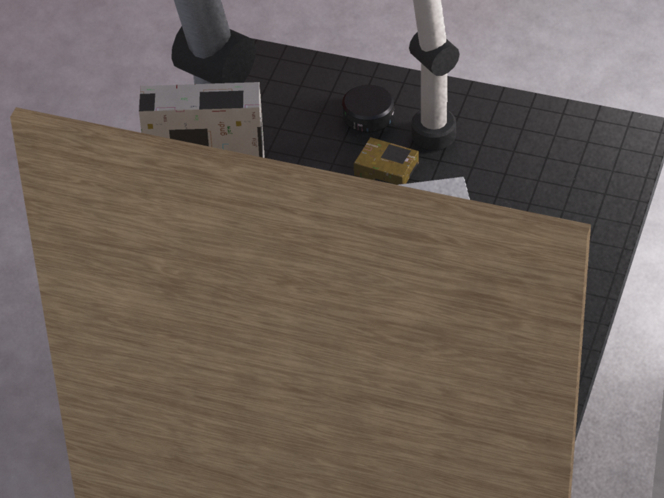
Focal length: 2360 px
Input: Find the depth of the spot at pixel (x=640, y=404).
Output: 423 centimeters
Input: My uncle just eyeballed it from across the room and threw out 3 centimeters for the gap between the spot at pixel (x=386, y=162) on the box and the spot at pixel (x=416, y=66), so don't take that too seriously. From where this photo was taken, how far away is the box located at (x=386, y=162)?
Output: 375 centimeters
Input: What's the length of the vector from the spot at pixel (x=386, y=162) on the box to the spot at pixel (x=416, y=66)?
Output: 116 centimeters
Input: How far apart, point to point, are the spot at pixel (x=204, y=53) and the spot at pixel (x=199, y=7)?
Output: 11 centimeters
